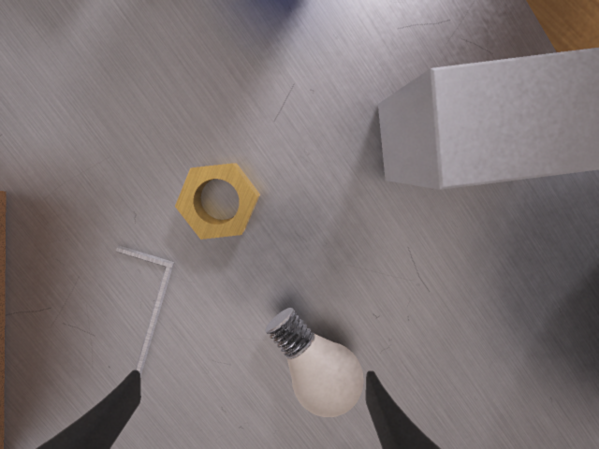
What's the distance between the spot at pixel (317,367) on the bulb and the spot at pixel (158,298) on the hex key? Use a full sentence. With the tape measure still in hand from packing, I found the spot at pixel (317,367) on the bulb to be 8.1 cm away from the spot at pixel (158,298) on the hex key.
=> In the real scene, the spot at pixel (317,367) on the bulb and the spot at pixel (158,298) on the hex key are separated by 8.1 cm, point to point.
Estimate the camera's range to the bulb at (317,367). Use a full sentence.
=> Relative to the camera, the bulb at (317,367) sits at a depth of 18.5 cm.
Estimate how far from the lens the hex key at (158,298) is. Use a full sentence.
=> The distance from the camera to the hex key at (158,298) is 20.5 cm.
